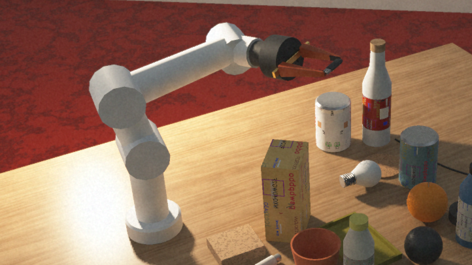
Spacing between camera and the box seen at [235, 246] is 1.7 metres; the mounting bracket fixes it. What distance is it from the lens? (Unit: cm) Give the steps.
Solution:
Depth = 170.0 cm (from the question)
Answer: 170.0 cm
